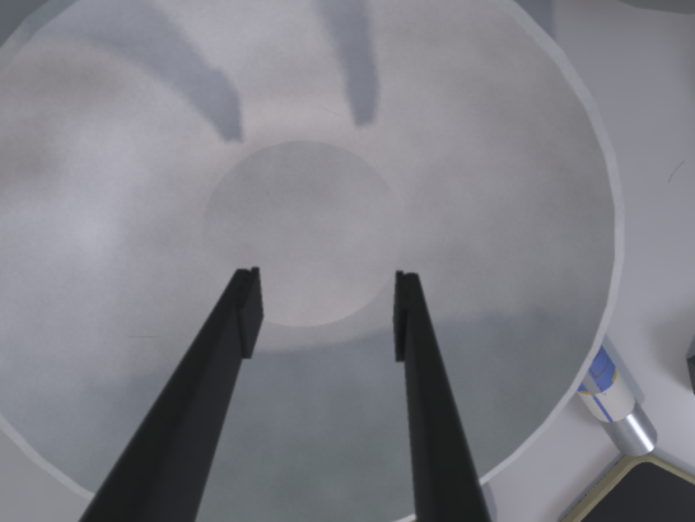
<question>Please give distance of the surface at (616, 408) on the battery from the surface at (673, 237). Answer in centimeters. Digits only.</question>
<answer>8.1</answer>
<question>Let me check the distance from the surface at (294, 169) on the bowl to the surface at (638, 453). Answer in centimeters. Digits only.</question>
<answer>21.4</answer>
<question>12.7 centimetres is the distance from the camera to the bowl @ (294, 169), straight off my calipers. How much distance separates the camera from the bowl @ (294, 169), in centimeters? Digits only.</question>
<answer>12.7</answer>
